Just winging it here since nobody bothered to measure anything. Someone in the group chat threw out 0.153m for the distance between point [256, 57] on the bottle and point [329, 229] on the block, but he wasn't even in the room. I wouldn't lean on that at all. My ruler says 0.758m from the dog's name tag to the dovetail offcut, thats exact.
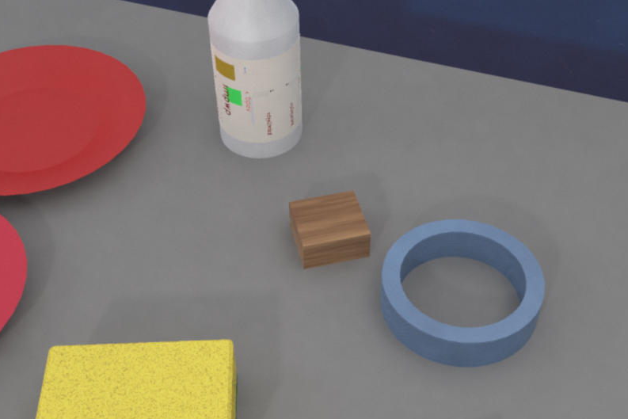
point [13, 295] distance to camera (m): 0.564
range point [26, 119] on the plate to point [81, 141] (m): 0.052
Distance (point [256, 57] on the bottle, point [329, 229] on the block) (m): 0.124
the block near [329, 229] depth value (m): 0.59
